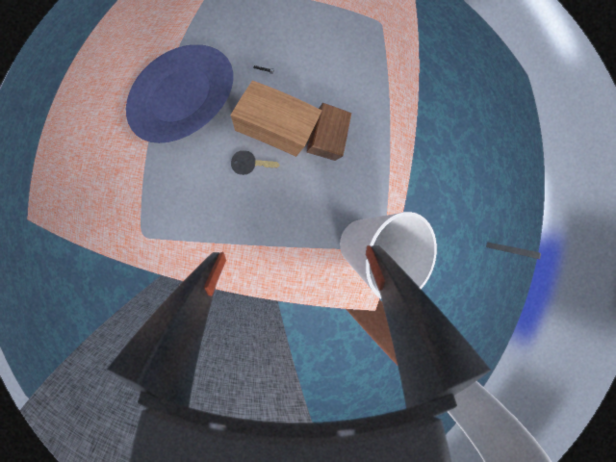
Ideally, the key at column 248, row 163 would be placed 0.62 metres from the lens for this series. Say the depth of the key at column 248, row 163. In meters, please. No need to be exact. The depth of the key at column 248, row 163 is 0.22 metres.
